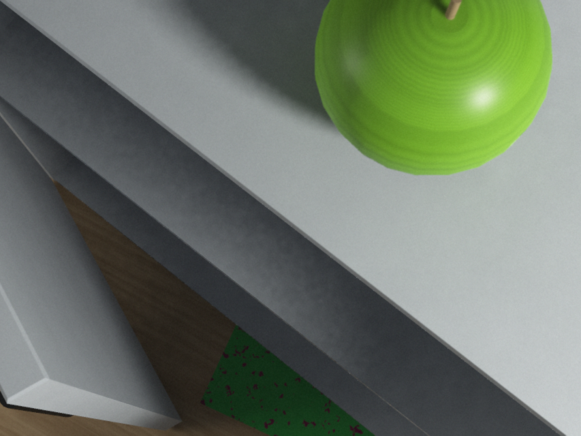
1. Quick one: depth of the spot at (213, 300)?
0.79 m
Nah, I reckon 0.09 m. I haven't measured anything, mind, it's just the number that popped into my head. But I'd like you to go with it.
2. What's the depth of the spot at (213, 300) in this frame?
0.79 m
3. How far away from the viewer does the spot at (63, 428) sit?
0.77 m
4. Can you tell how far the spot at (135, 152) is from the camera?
0.57 m
